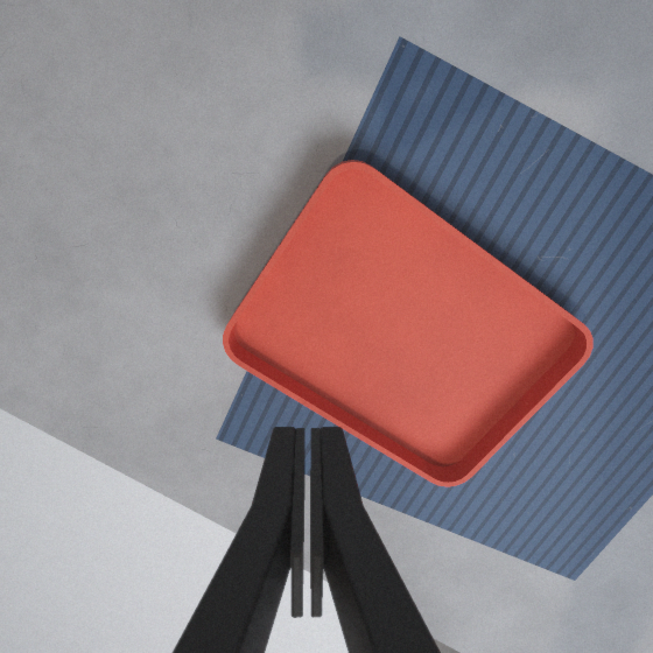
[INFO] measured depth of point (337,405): 310 mm
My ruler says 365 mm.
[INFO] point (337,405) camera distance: 365 mm
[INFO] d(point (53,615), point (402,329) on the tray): 1722 mm
